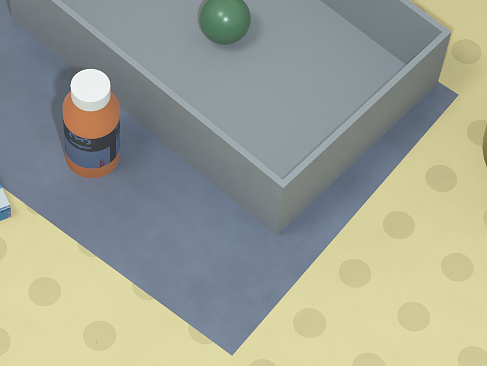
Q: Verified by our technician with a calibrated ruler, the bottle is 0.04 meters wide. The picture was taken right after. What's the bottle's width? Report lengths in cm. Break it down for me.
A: Actual size = 4.0 cm (as stated)
There's nothing to calculate: the width is 4.0 cm.
